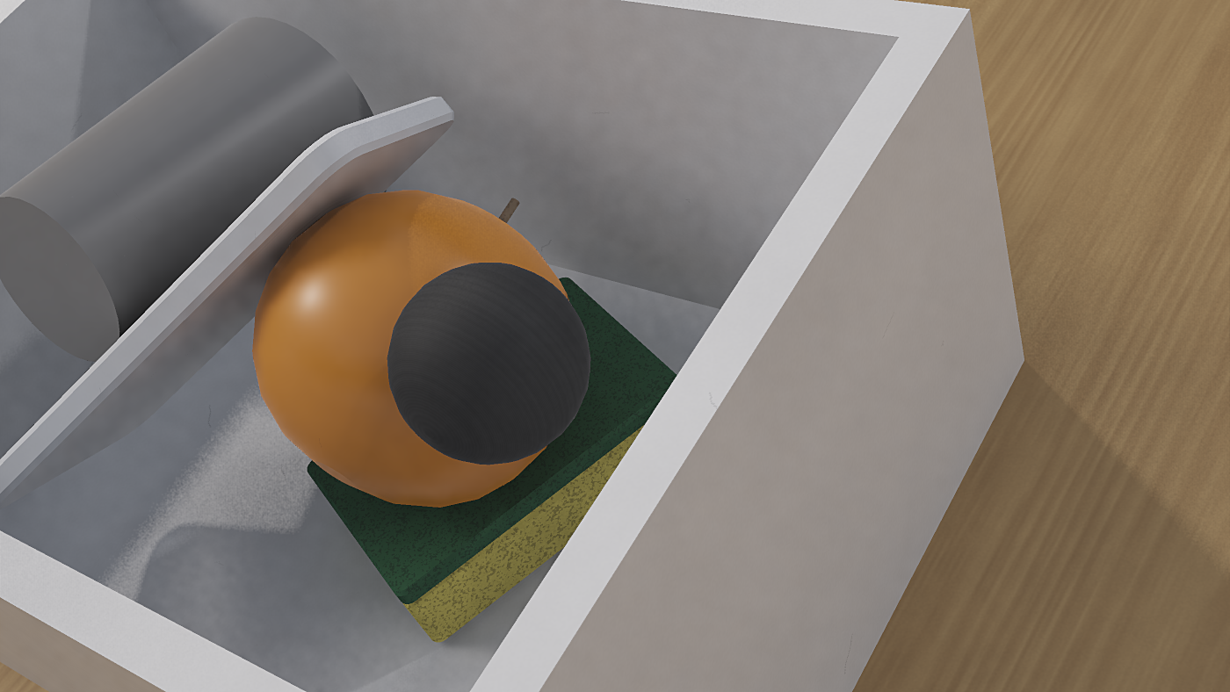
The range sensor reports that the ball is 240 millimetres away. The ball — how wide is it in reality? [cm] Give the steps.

Distance from the camera = 24.0 cm (as stated)
Edge pixels: (387, 363), (589, 363)
Span in the image = 589 - 387 = 202 px
Focal length ≈ 1460 px
Physical span = distance from the camera · span in the image / focal length = 24.0 · 202 / 1460 = 3.3 cm
